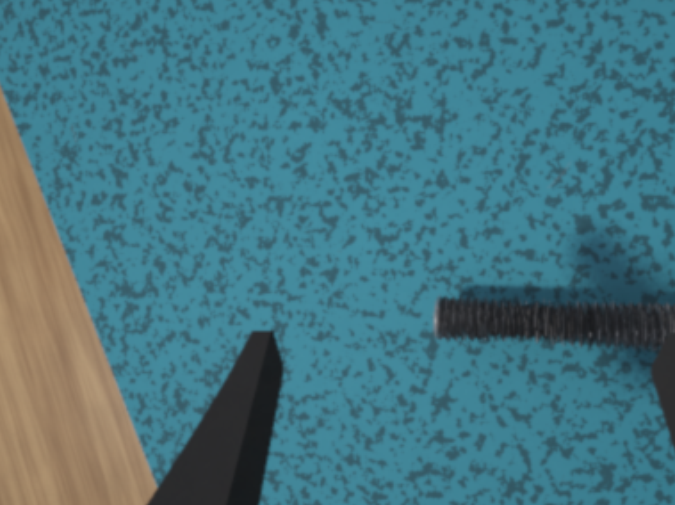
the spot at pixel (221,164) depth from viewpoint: 23.5 centimeters
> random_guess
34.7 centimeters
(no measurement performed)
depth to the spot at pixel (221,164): 23.5 centimeters
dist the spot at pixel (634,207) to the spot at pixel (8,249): 26.8 centimeters
